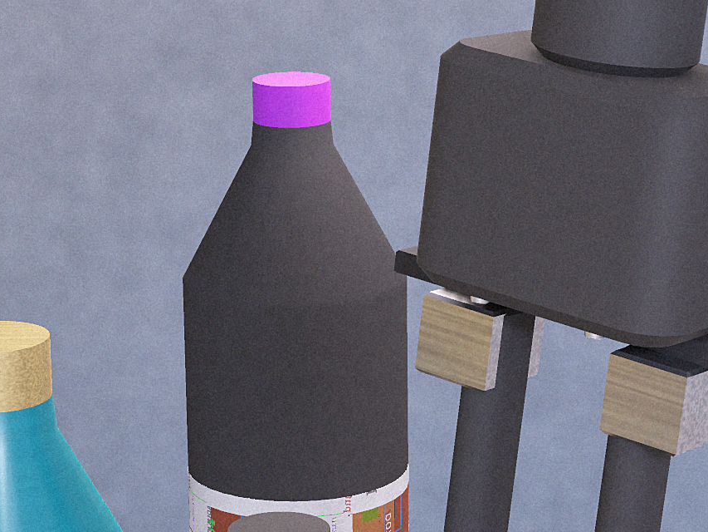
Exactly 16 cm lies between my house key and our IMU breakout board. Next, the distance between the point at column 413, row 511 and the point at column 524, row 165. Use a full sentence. The Euclidean distance from the point at column 413, row 511 to the point at column 524, row 165 measures 310.3 cm.
